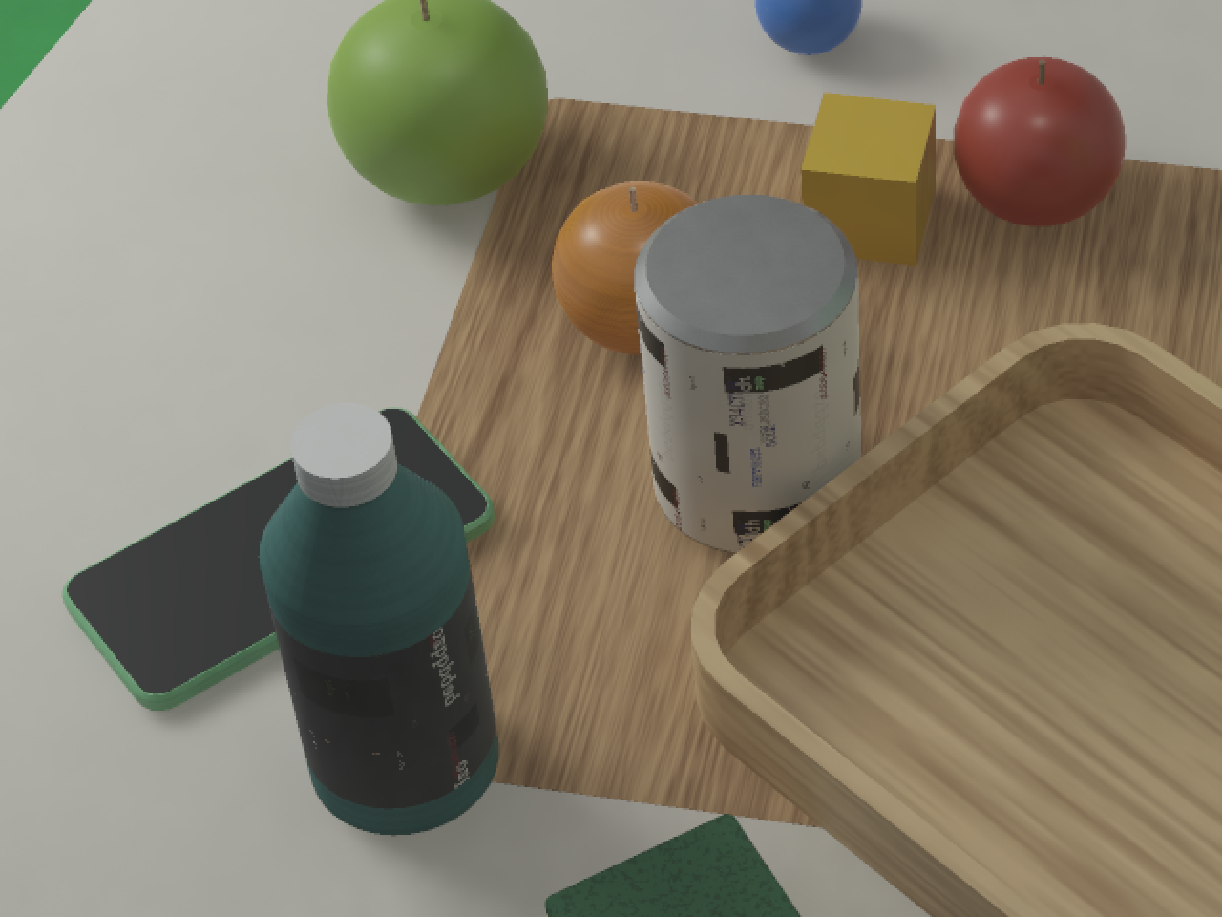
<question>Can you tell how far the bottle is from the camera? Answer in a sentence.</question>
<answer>Its depth is about 0.98 m.</answer>
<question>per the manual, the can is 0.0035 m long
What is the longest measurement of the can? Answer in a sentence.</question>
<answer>I think there's been a mix-up: it looks like 0.11 m, not 0.0035 m.</answer>
